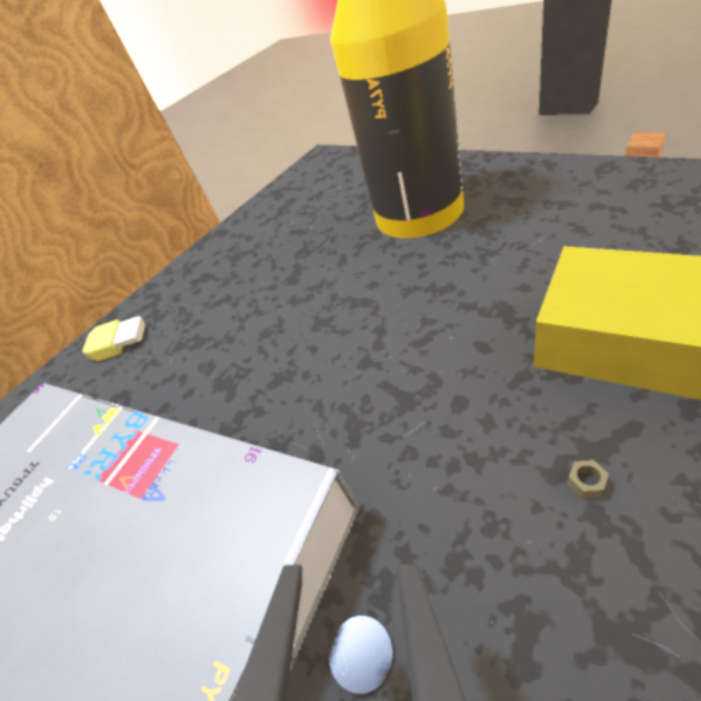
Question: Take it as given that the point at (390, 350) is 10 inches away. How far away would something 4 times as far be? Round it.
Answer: 40 inches

